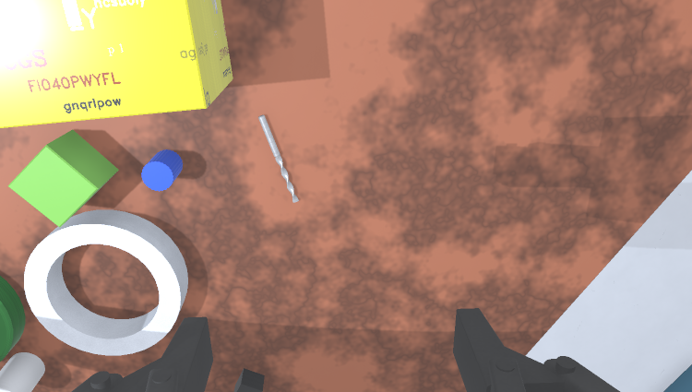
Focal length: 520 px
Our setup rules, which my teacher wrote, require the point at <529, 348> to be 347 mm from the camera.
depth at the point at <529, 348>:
424 mm
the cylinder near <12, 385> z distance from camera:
367 mm
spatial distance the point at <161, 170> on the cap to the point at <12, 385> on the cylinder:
201 mm
